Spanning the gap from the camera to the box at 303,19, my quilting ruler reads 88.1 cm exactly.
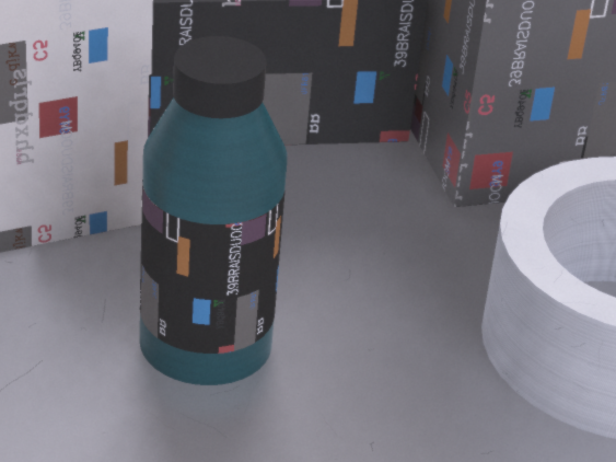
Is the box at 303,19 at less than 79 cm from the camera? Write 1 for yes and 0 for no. 0
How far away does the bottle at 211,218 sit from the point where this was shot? That's 71.4 cm.
